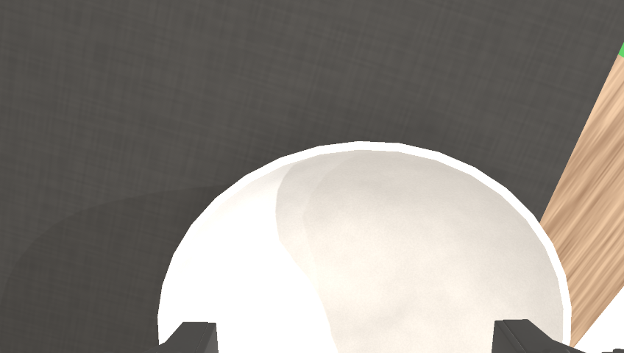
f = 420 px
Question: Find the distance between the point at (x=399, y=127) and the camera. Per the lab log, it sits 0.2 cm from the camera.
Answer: It looks closer to 0.2 meters, so I'd double-check that 0.2 cm.

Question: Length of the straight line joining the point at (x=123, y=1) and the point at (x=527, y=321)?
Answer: Around 0.2 meters.

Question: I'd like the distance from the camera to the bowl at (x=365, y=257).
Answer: 0.21 meters.

